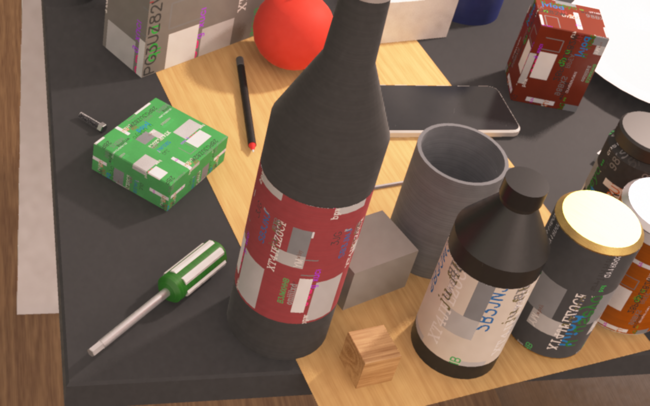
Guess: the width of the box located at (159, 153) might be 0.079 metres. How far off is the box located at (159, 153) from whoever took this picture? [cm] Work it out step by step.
Real span: about 8.2 cm
Edges: (115, 127), (204, 177)
Apparent span = sqrt((204 - 115)^2 + (177 - 127)^2) = 102 px
Focal length: about 1040 px
Depth = focal length * real span / apparent span = 1040 * 8.2 / 102 = 83.6 cm
